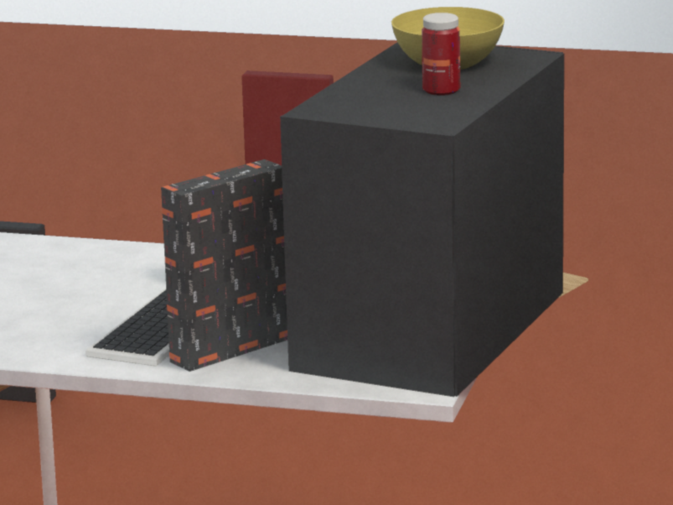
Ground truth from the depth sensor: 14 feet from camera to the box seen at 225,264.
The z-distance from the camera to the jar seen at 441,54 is 13.7 feet.
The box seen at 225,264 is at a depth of 14 feet.
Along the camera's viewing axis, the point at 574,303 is 22.3 feet out.
